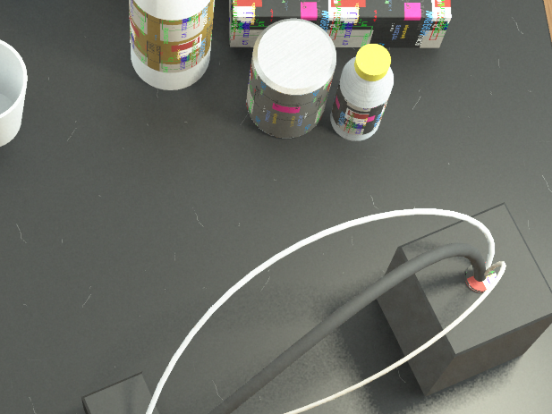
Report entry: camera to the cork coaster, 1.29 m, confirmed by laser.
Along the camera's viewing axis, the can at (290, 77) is 1.4 m out.
